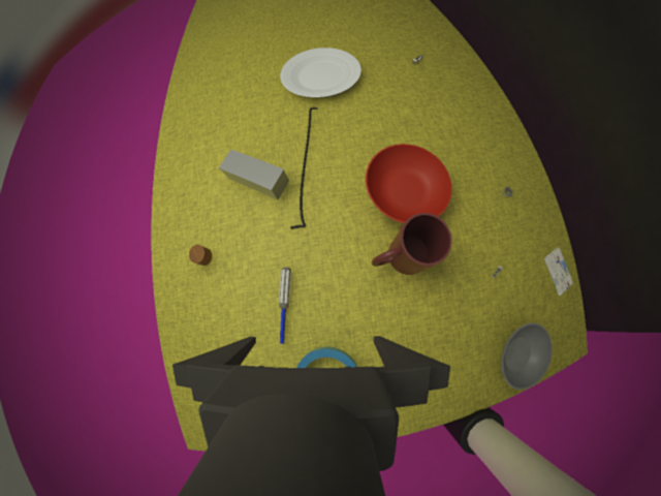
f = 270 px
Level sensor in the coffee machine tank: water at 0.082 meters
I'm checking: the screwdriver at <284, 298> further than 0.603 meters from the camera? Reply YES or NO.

NO

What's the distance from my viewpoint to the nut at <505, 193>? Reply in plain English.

The distance between the lens and the nut at <505, 193> is 0.428 meters.

